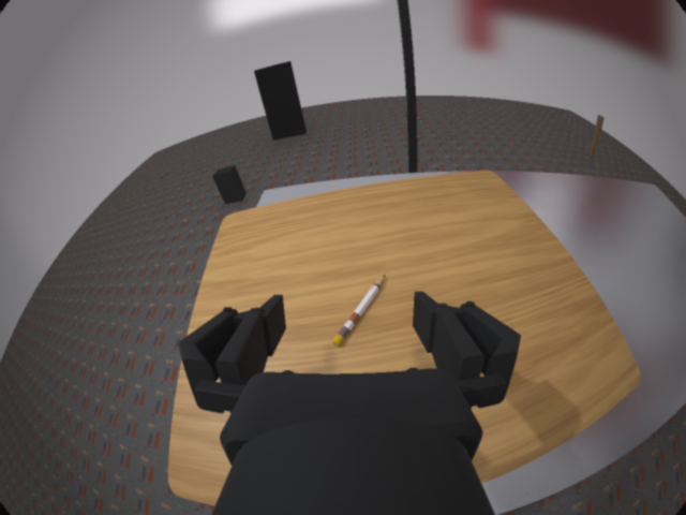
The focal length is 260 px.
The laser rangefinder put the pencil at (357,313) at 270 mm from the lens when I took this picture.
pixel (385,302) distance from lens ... 285 mm
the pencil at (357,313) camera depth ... 270 mm
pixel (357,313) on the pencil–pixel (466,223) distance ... 216 mm
